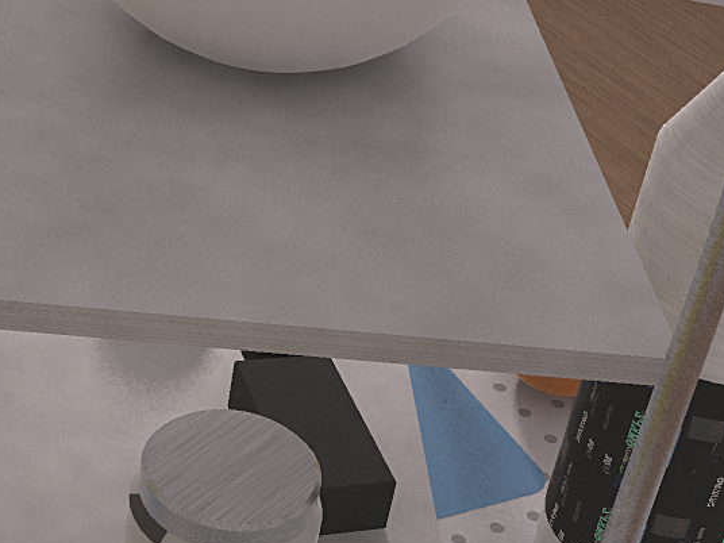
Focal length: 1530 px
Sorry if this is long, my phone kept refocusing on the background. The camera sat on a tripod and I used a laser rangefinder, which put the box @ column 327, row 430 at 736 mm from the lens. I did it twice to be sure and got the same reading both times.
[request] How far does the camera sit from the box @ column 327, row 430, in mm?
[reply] 736 mm
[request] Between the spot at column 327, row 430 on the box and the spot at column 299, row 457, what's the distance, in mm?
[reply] Around 126 mm
